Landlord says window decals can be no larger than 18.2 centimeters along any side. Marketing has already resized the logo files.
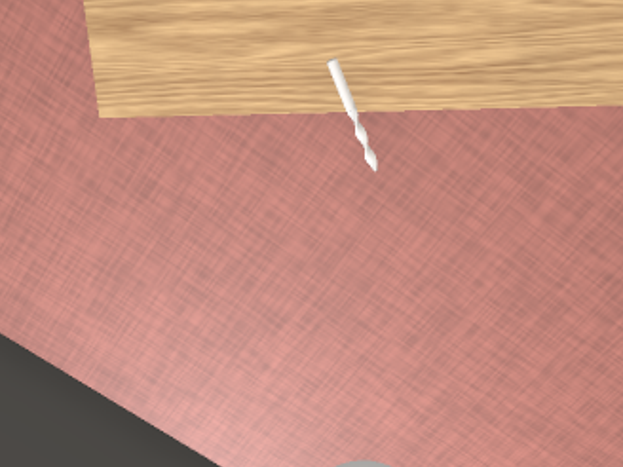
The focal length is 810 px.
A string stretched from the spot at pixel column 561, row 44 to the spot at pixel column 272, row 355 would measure 28.7 centimeters.
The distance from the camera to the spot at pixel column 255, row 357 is 59.3 centimeters.
